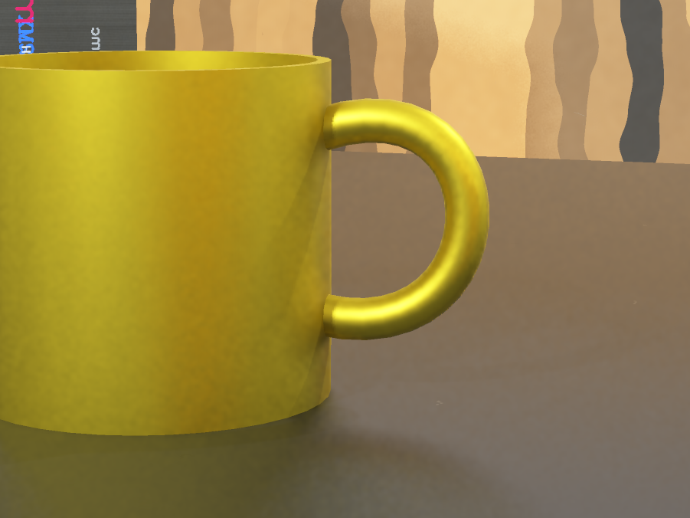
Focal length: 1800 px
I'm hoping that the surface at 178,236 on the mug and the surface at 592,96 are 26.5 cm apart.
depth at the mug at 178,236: 37.8 cm.
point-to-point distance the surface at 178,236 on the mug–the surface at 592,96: 89.2 cm.
